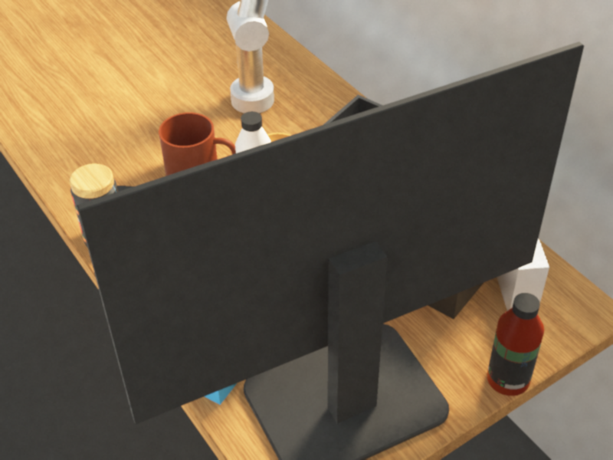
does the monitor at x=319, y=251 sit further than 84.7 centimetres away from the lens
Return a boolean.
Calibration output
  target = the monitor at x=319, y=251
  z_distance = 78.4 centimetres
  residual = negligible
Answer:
False
